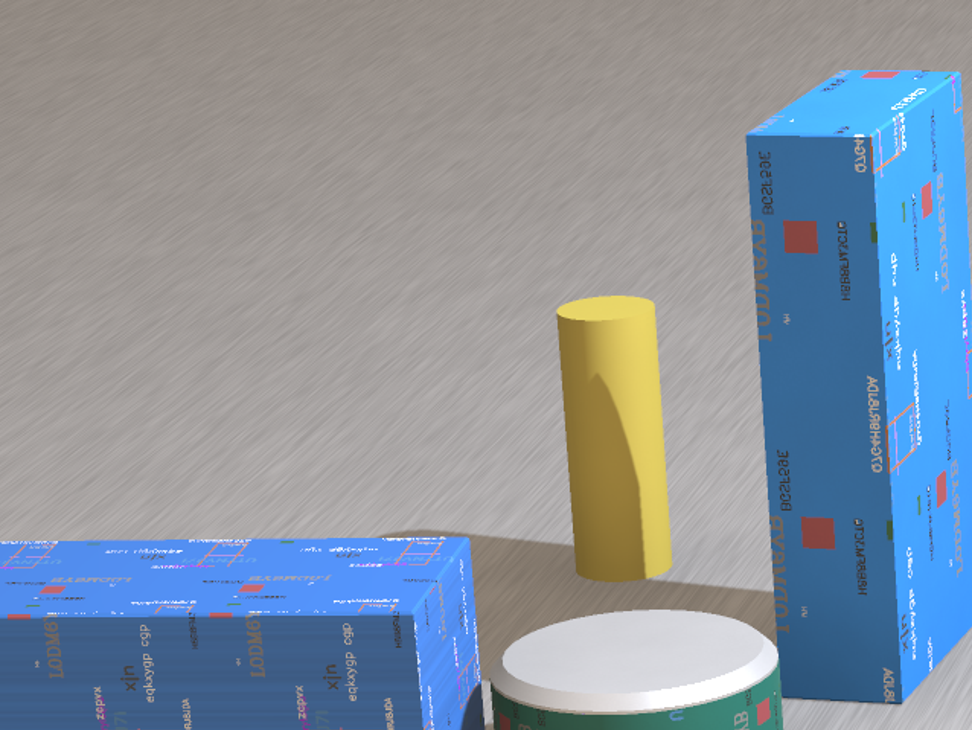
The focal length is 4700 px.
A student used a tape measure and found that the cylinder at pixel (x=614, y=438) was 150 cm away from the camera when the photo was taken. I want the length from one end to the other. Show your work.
Depth ≈ 150.0 cm (given)
Opposite edges: (604, 296), (625, 582)
Apparent span = √((625 − 604)² + (582 − 296)²) = 287 px
Real span = depth × apparent span / focal length = 150.0 × 287 / 4700 = 9.2 cm
